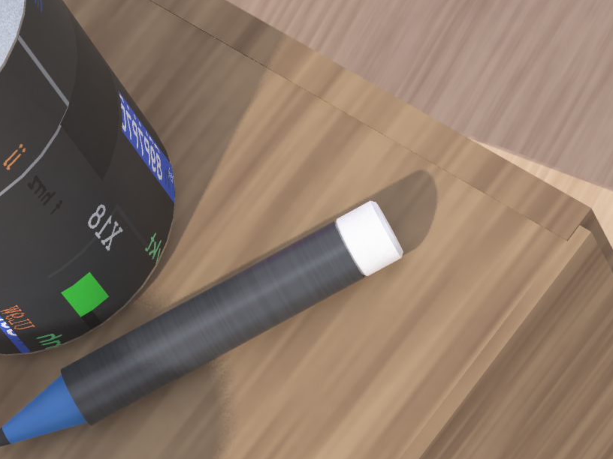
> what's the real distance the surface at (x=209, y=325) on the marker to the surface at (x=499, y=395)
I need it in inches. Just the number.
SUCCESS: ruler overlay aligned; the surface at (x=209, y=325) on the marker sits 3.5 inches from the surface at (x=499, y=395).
3.5
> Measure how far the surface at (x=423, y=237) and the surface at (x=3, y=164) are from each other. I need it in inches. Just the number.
5.5
